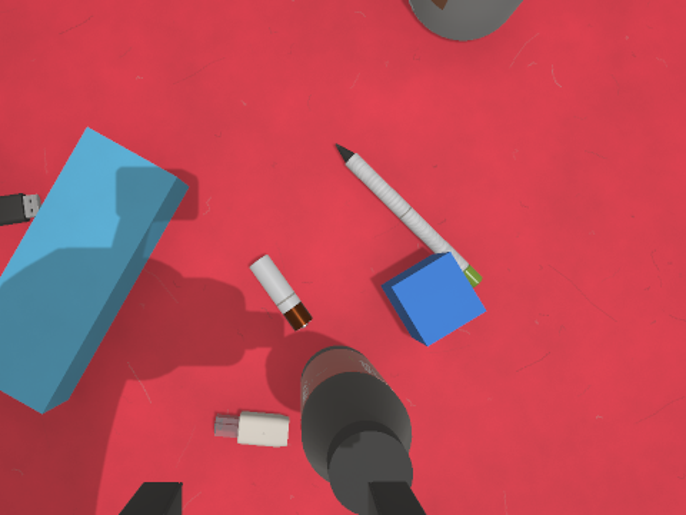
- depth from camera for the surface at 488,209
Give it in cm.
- 33.7 cm
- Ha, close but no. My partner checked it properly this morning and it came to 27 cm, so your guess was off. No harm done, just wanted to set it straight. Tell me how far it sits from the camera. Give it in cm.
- 27 cm
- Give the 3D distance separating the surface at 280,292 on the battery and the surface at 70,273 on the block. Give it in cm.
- 9.9 cm
